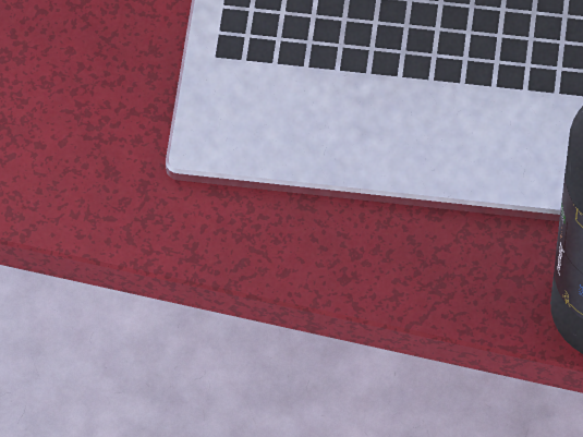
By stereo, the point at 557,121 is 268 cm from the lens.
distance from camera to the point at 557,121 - 268 cm
